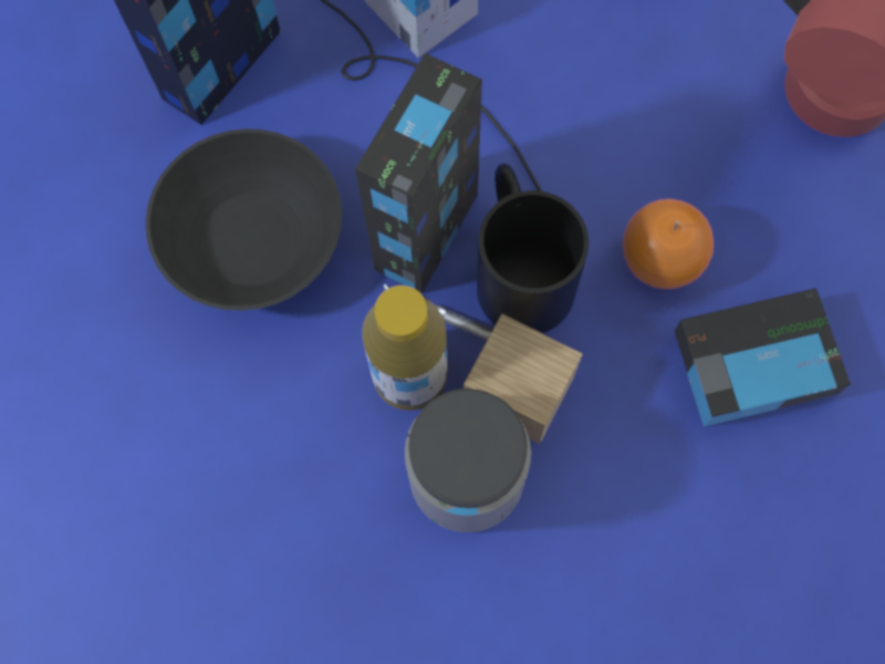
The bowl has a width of 132 mm.
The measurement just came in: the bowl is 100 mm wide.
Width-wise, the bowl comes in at 100 mm.
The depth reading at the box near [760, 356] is 589 mm.
